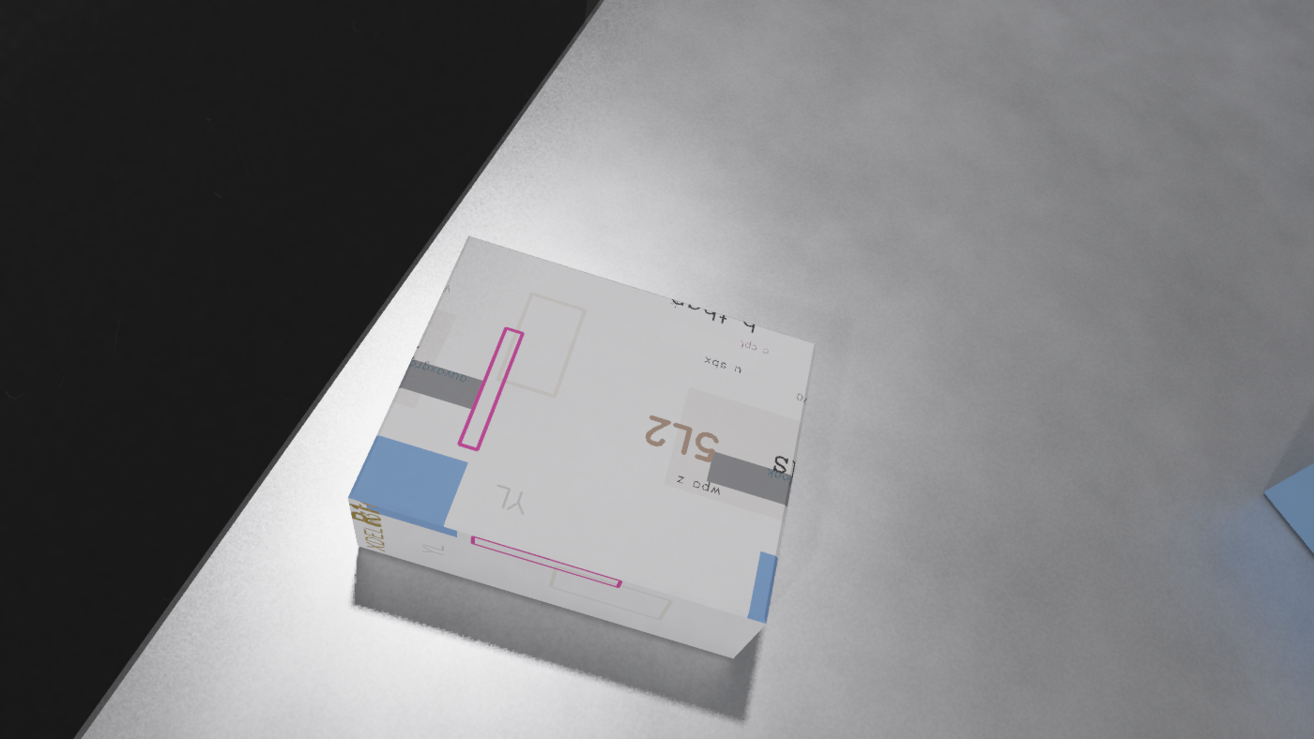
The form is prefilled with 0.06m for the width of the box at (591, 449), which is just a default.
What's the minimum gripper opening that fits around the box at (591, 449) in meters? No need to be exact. 0.08m
